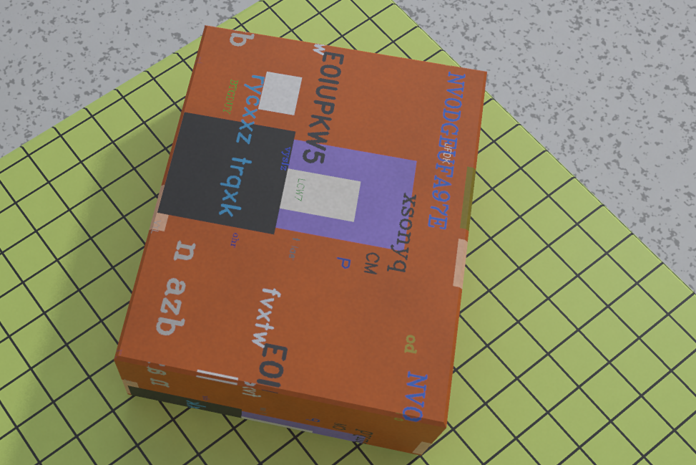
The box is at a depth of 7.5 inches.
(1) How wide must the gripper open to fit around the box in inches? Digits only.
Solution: 2.6
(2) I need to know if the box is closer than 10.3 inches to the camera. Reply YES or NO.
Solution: YES
